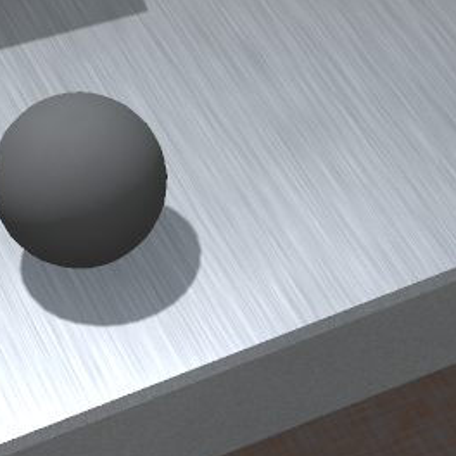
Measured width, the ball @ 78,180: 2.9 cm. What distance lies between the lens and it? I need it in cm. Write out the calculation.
Actual size = 2.9 cm (from the question)
Opposite edges: (17, 242), (141, 118)
Size in the image = √((141 − 17)² + (242 − 118)²) = 175 px
Focal length ≈ 2640 px
Distance from the camera = focal length × actual size ÷ size in the image = 2640 × 2.9 ÷ 175 = 43.7 cm
